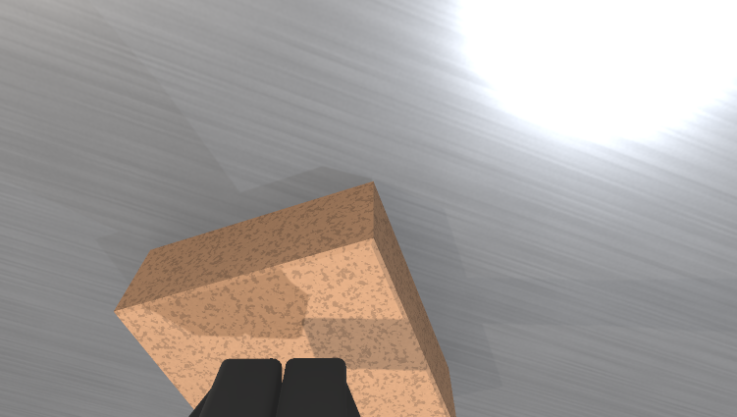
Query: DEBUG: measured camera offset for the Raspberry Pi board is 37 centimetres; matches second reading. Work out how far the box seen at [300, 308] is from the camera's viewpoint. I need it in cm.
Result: approximately 10.8 centimetres
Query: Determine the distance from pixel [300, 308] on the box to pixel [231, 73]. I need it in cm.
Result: approximately 5 centimetres
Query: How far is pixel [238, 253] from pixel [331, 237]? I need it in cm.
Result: approximately 2.2 centimetres
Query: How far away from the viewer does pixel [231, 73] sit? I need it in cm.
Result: approximately 10.5 centimetres
